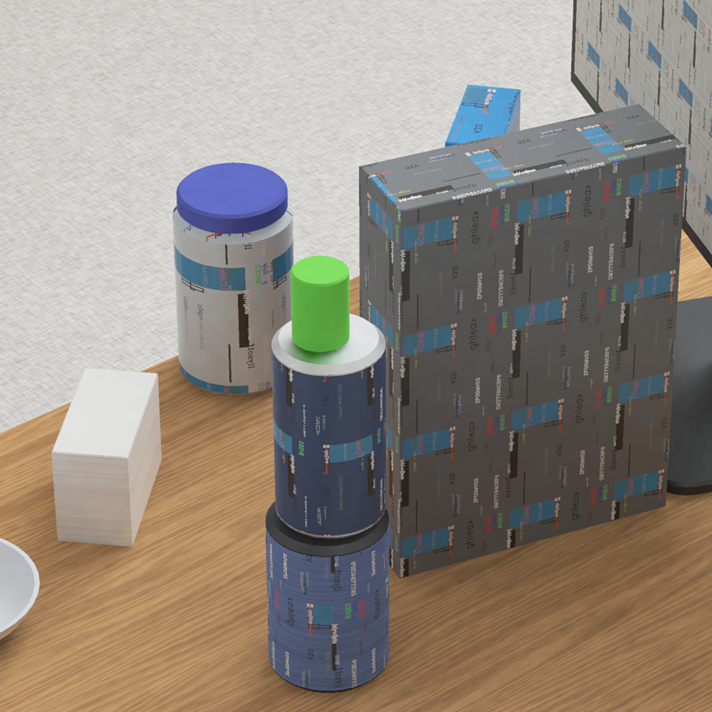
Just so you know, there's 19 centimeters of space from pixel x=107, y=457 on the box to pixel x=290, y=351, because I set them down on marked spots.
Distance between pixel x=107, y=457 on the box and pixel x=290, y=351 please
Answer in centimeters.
19
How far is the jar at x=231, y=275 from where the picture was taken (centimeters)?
168
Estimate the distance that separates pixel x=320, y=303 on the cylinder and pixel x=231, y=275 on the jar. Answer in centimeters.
28
